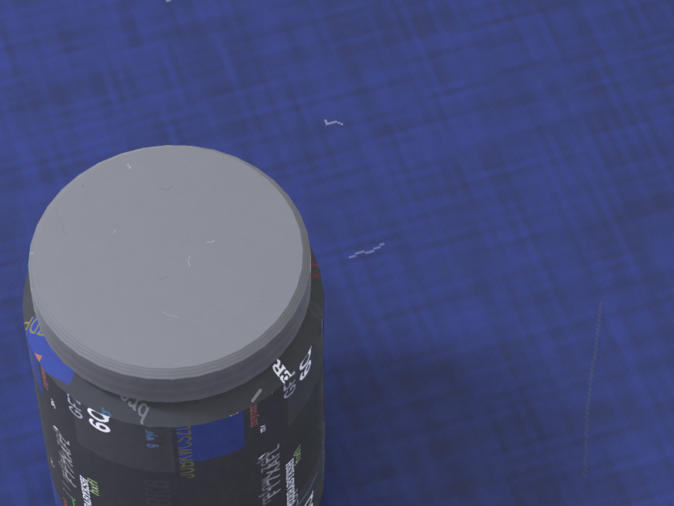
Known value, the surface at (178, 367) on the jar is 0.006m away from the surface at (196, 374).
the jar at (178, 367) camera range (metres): 0.823
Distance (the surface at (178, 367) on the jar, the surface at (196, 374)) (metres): 0.006
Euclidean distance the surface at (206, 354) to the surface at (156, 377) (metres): 0.016
